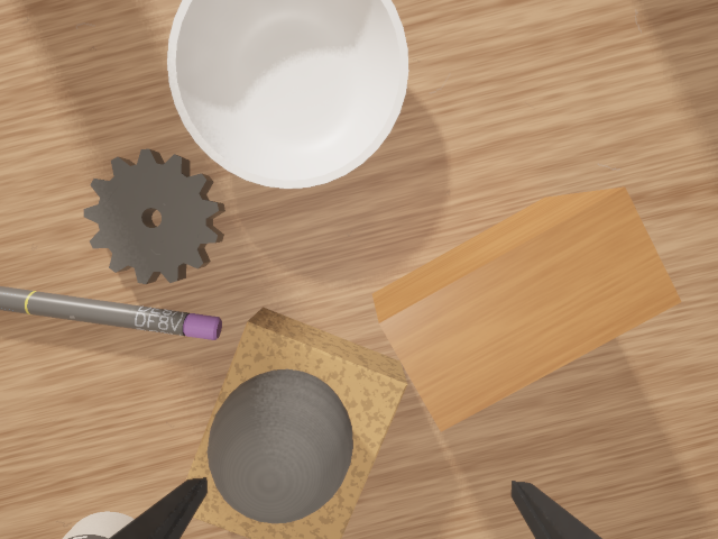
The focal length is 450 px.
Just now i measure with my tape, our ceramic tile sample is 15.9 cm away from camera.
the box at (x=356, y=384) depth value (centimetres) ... 16.7
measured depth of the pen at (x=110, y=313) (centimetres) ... 18.4
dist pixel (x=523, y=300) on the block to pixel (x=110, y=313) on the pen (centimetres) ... 15.8
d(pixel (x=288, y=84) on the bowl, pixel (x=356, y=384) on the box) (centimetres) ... 12
